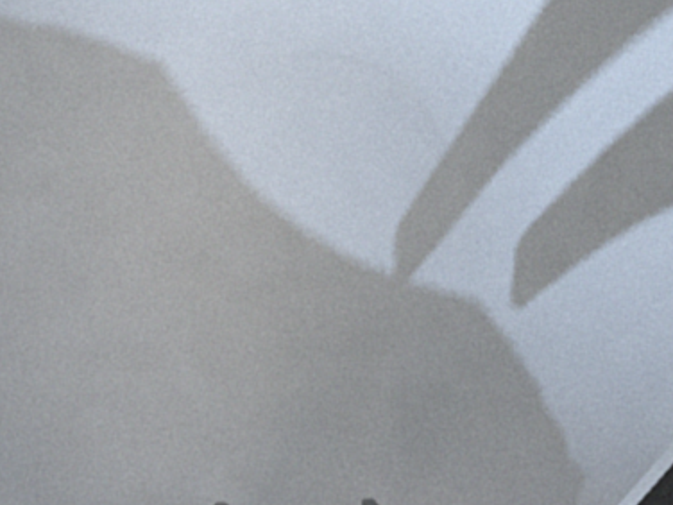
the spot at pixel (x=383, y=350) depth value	16.6 cm
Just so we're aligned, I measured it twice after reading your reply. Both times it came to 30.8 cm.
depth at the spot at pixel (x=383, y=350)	30.8 cm
